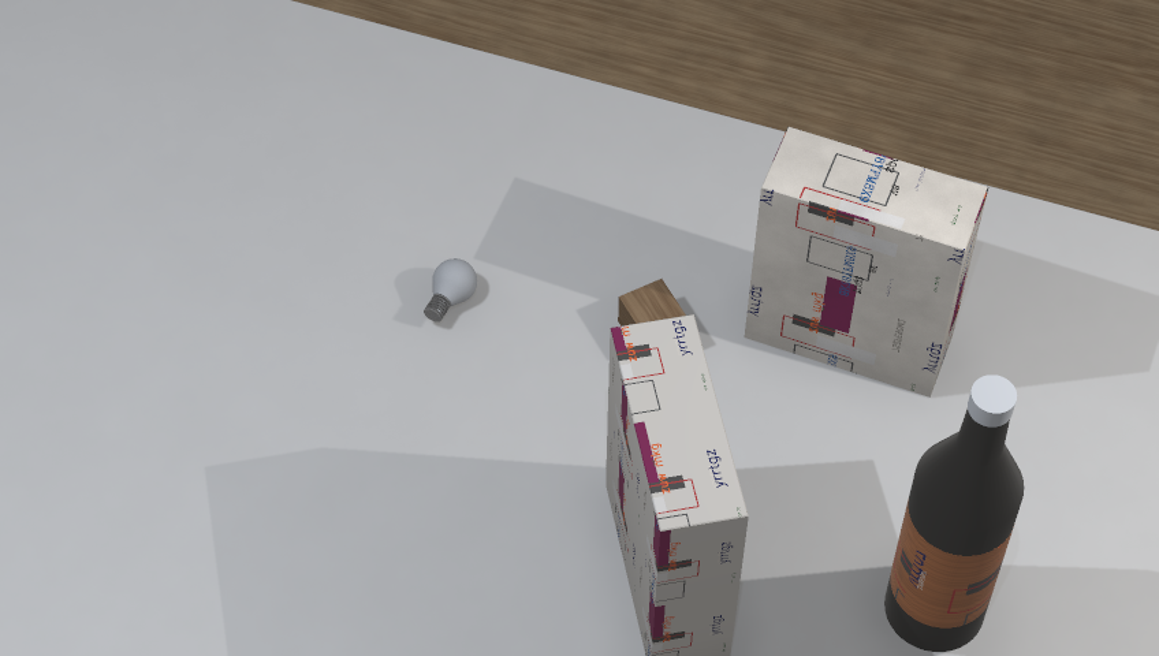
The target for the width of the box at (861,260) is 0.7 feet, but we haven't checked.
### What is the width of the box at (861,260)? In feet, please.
0.5 feet

